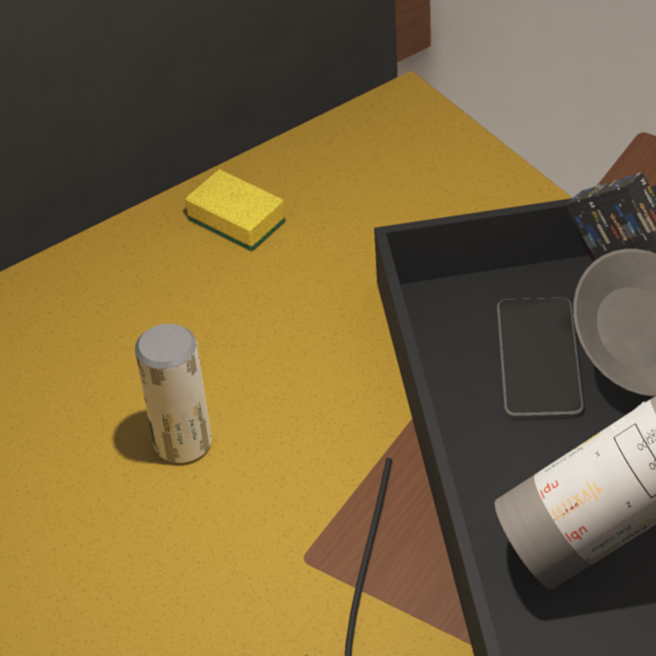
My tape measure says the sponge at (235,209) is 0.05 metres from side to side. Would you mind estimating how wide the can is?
0.04 metres

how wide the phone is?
0.06 metres

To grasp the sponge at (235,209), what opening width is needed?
0.05 metres

